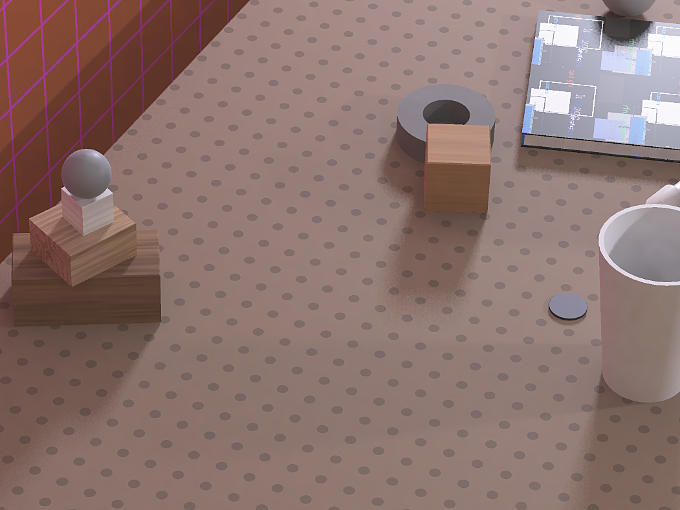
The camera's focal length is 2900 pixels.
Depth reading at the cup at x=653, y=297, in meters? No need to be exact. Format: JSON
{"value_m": 1.7}

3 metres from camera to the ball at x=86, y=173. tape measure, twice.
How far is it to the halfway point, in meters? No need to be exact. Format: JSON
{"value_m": 1.5}

